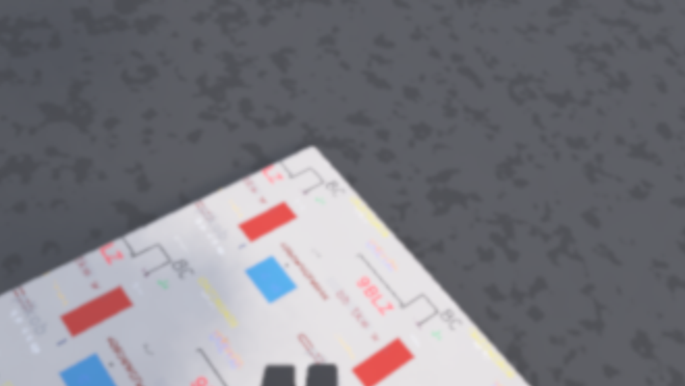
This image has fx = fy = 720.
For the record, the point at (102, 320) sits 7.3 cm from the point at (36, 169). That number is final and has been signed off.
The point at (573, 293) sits 25.5 cm from the camera.
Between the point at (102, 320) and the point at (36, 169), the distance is 7.3 cm.
